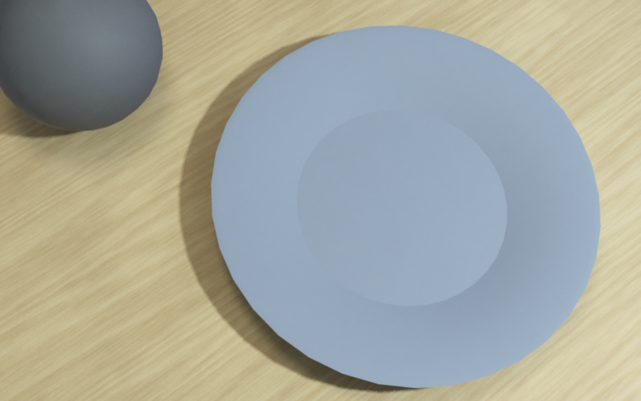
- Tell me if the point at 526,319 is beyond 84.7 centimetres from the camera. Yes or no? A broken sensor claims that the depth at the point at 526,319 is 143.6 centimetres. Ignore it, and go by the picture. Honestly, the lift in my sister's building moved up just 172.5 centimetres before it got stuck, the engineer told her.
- No
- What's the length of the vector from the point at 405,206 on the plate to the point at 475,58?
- They're about 7.3 centimetres apart.
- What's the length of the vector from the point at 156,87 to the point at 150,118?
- Roughly 1.5 centimetres in a straight line.
